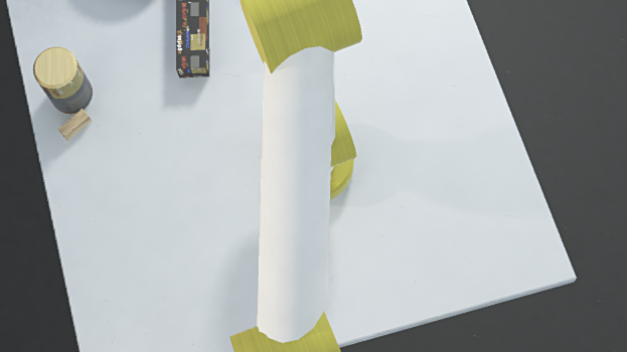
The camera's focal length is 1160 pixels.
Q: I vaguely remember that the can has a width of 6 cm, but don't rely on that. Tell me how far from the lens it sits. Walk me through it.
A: Actual span ≈ 6.4 cm
Edges: (44, 91), (82, 68)
Apparent span = √((82 − 44)² + (91 − 68)²) = 44 px
Distance from the camera = focal length × actual span ÷ apparent span = 1160 × 6.4 ÷ 44 = 168.7 cm
